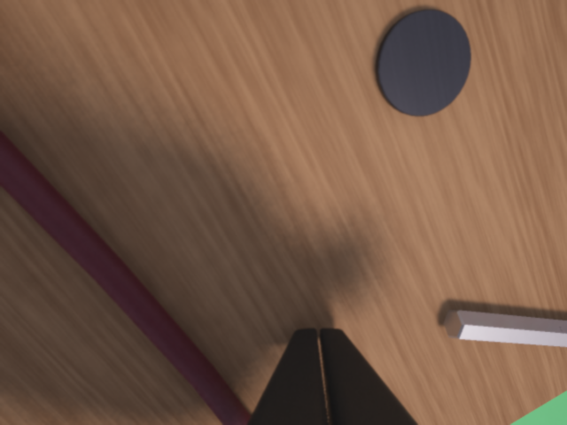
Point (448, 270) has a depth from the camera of 11 cm.
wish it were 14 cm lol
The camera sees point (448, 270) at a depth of 11 cm.
